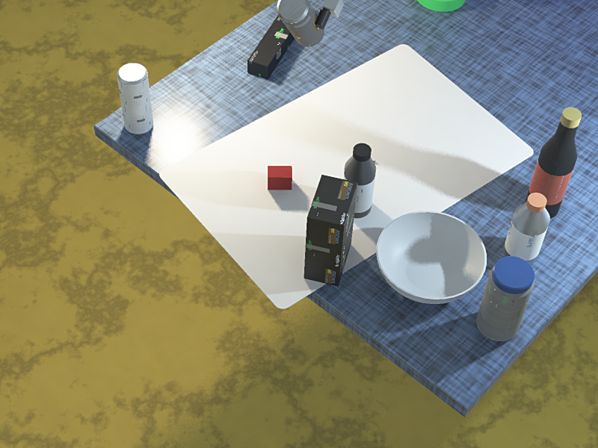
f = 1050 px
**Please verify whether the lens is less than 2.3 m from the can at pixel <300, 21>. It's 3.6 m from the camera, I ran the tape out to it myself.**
No.

